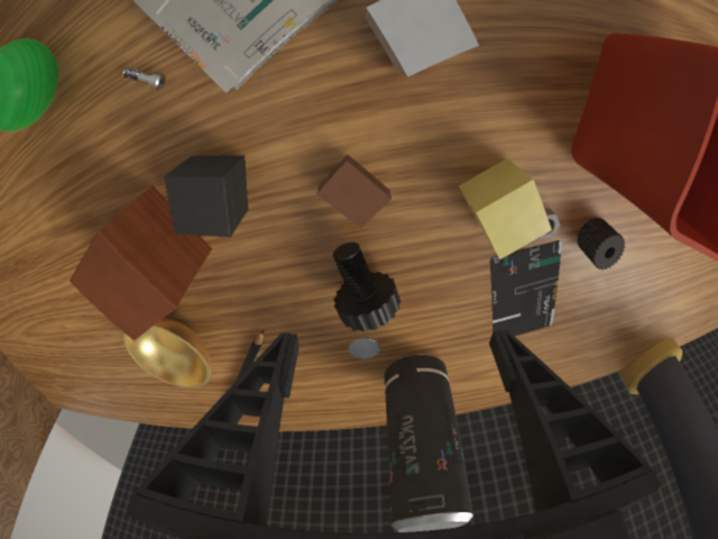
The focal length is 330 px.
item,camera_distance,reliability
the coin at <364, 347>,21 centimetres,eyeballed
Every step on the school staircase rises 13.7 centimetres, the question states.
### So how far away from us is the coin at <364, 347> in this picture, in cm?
24.6 centimetres or so.

